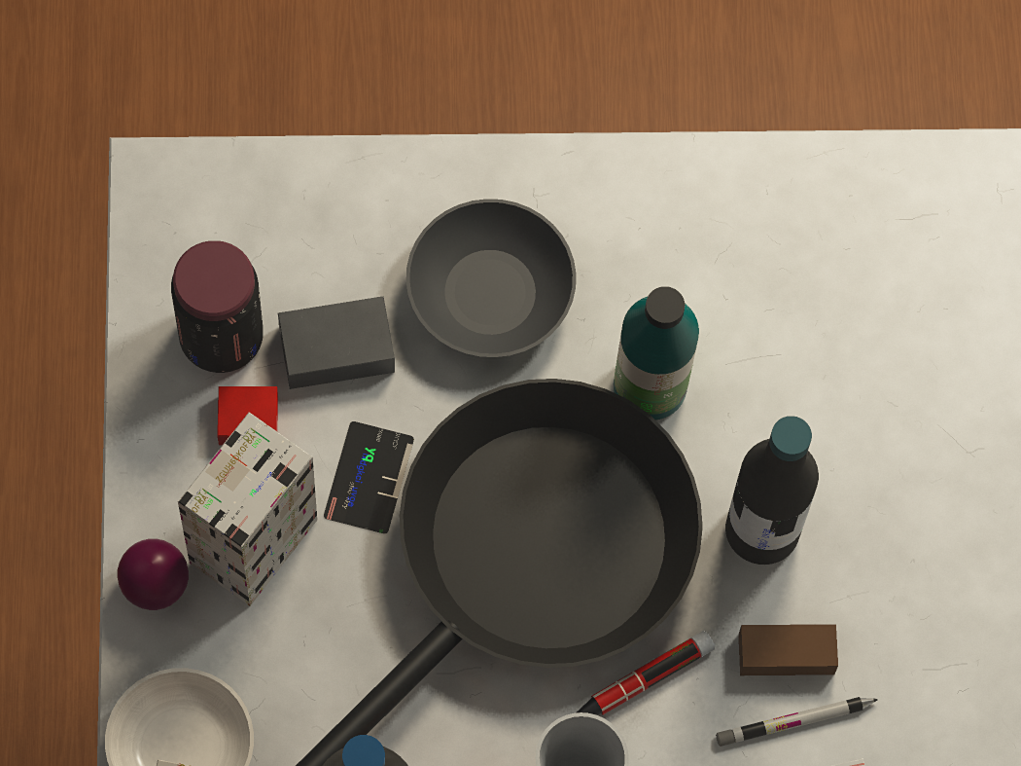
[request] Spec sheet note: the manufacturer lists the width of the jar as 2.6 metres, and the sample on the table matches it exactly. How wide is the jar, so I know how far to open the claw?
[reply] I think there's been a mix-up: it looks like 0.07 metres, not 2.6 metres.
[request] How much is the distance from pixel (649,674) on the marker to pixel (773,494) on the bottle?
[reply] 0.19 metres.
